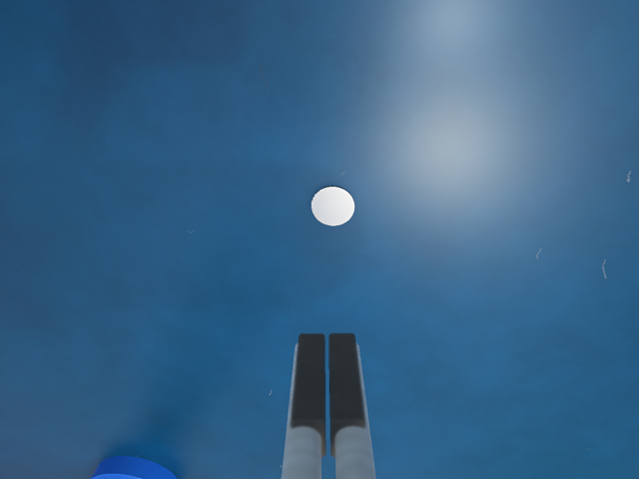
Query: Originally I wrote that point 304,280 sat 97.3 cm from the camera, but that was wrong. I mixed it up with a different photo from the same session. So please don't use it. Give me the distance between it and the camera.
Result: 24.2 cm
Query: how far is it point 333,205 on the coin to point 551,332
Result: 17.5 cm
